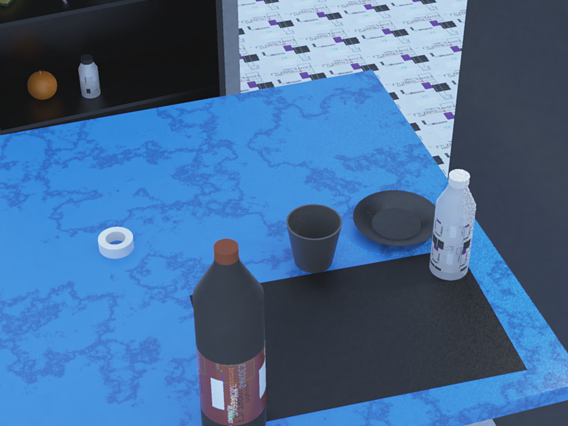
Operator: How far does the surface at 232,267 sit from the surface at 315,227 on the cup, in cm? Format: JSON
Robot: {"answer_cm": 46}
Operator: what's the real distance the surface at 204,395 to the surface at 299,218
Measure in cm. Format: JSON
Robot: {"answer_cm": 40}
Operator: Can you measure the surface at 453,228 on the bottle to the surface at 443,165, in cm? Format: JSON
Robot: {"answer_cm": 153}
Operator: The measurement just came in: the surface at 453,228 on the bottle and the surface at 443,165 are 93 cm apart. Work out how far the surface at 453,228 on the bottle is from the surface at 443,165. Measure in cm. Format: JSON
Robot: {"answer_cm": 93}
